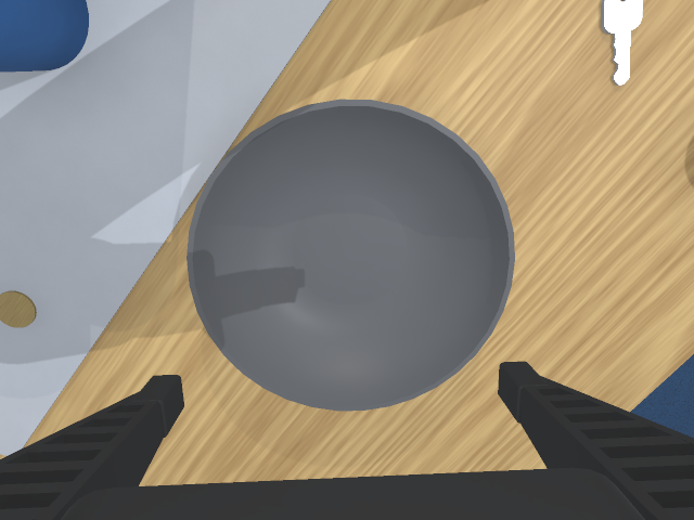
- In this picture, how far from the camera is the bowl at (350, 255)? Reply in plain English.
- Estimated at 27.3 centimeters.
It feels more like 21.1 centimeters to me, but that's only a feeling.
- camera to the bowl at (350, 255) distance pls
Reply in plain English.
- Its depth is about 27.3 centimeters.
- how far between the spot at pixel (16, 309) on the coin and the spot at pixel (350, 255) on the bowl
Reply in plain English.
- Somewhere around 21 centimeters.
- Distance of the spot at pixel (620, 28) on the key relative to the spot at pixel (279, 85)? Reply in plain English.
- That's roughly 18.7 centimeters.
